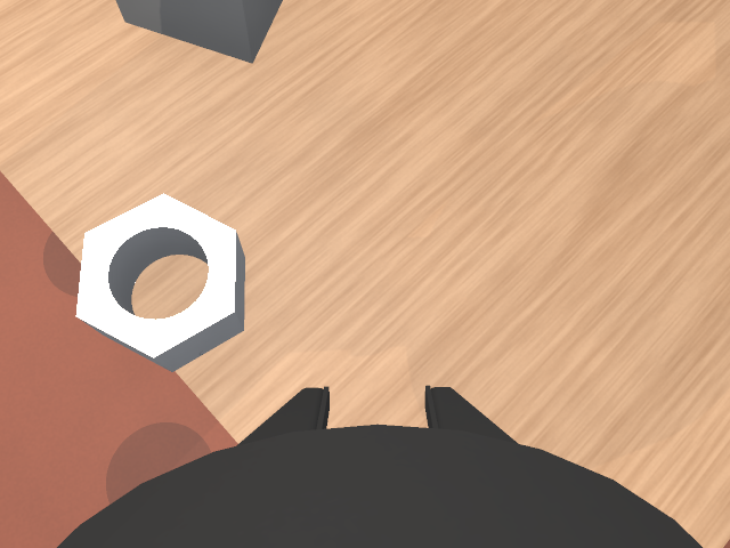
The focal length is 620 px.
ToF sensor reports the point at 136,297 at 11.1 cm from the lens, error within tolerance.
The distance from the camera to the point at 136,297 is 11.1 cm.
